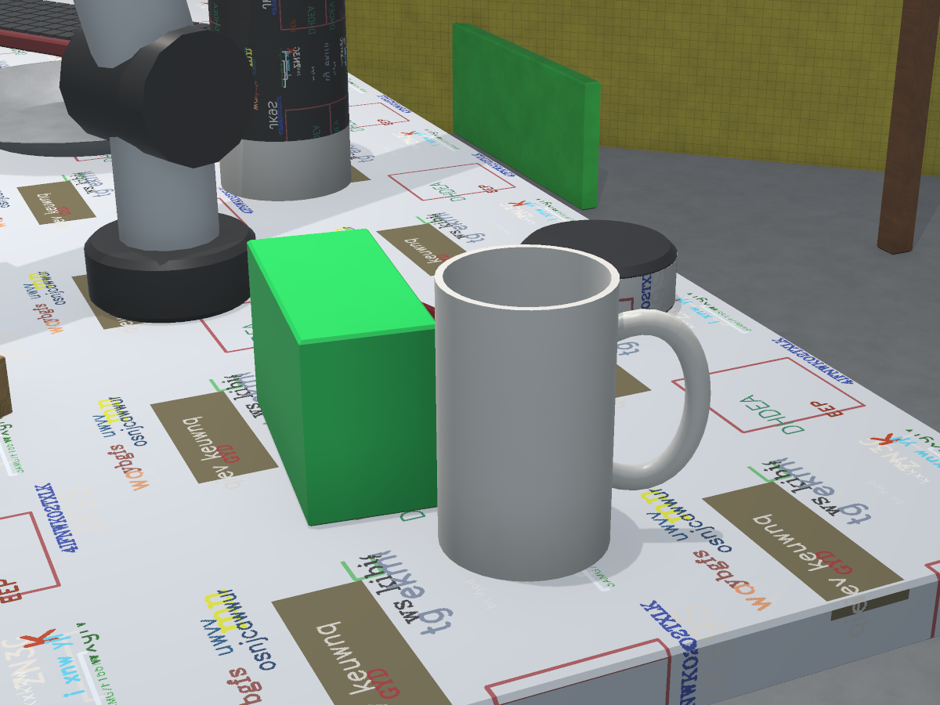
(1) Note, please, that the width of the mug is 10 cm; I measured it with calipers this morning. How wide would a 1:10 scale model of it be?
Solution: Going by the figure you gave, it's 1 cm.
